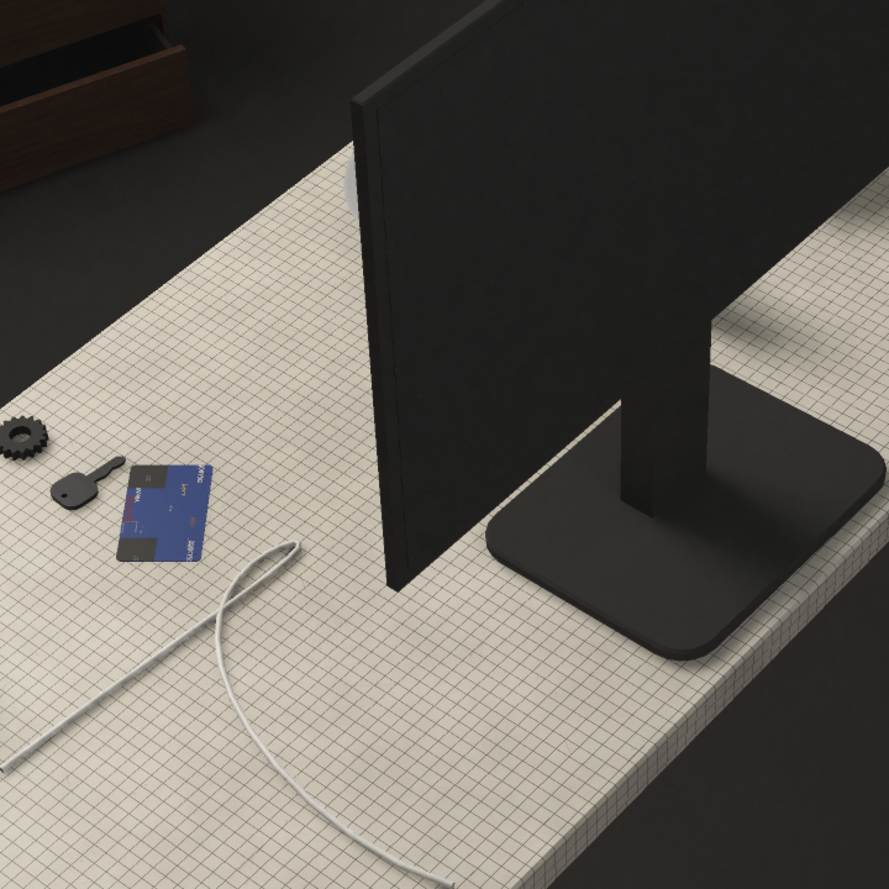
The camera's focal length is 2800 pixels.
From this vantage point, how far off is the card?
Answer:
~1.79 m
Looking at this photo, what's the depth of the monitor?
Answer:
~1.54 m
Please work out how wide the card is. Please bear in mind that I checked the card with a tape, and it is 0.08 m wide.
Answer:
0.08 m
